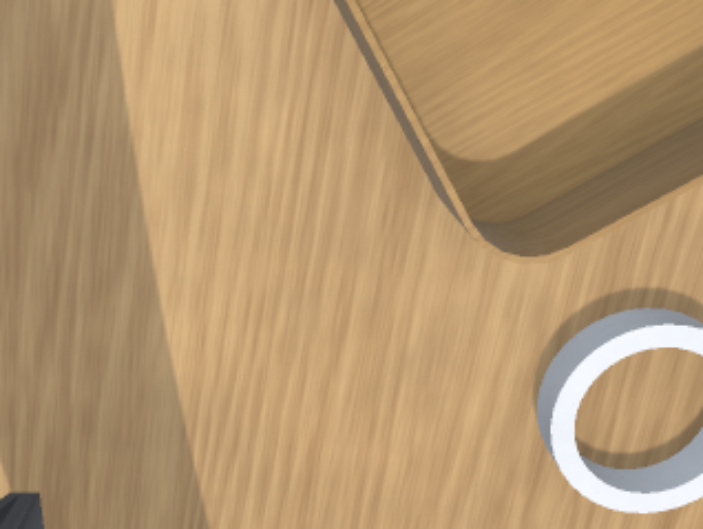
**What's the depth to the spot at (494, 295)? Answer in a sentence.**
The camera depth at the spot at (494, 295) is 435 millimeters.

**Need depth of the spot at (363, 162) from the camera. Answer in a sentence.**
The camera sees the spot at (363, 162) at a depth of 413 millimeters.

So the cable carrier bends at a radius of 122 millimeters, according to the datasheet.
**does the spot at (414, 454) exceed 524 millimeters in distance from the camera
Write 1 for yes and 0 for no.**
0

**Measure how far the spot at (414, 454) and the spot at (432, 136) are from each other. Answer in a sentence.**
As the crow flies, the spot at (414, 454) to the spot at (432, 136) is 161 millimeters.

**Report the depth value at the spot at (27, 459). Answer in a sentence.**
Relative to the camera, the spot at (27, 459) sits at a depth of 438 millimeters.

